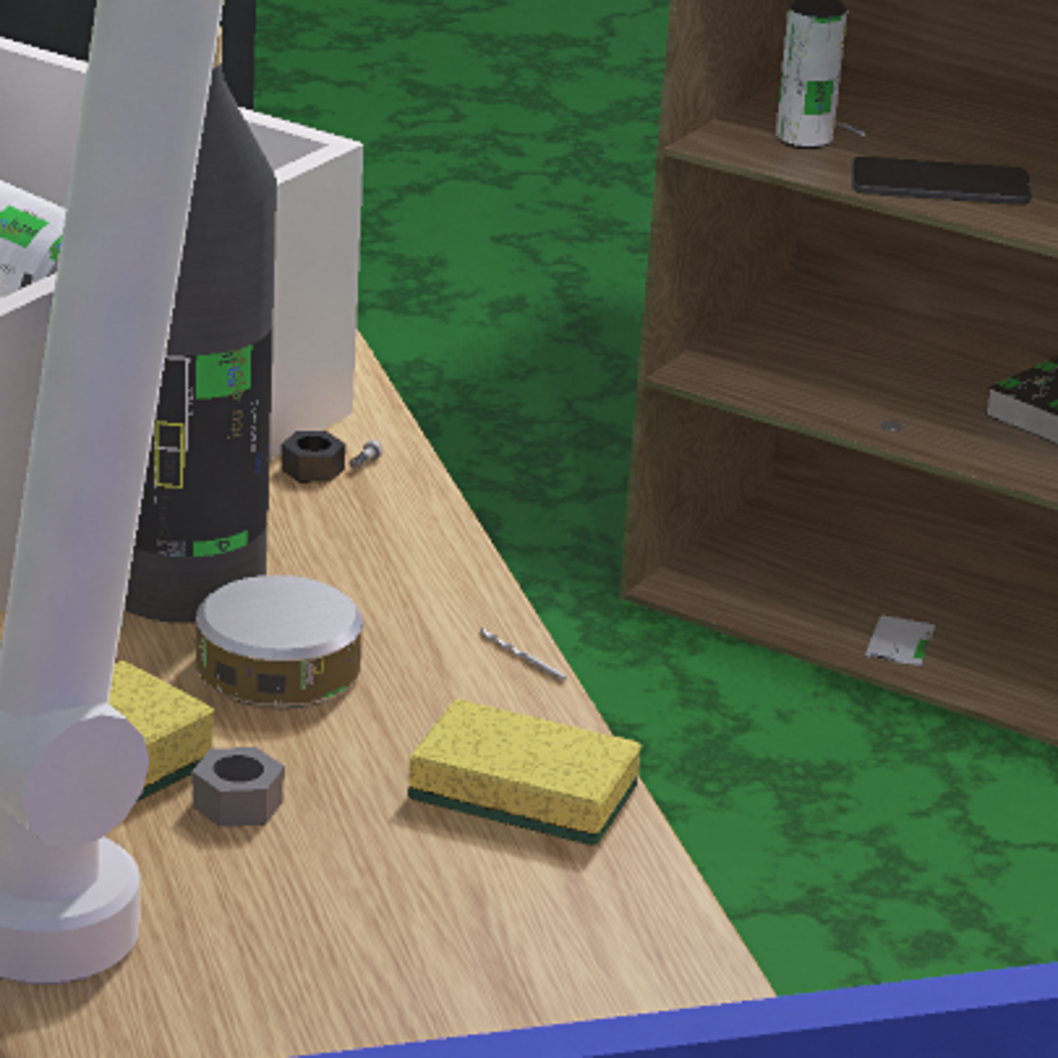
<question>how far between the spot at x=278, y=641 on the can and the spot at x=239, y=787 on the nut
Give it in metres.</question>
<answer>approx. 0.12 m</answer>
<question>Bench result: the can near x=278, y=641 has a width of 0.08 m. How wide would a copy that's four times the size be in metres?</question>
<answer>0.32 m</answer>
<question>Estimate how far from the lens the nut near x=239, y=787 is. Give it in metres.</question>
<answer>approx. 1.52 m</answer>
